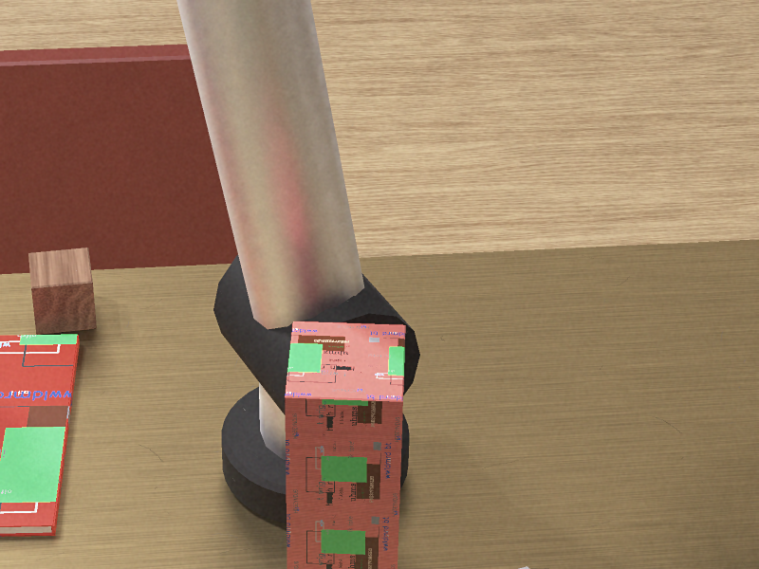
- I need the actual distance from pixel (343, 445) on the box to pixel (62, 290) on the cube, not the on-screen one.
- Just about 402 millimeters.
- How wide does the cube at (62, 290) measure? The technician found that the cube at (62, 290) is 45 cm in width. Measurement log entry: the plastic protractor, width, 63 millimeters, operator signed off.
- 45 cm can't be right. It looks like about 45 millimeters.
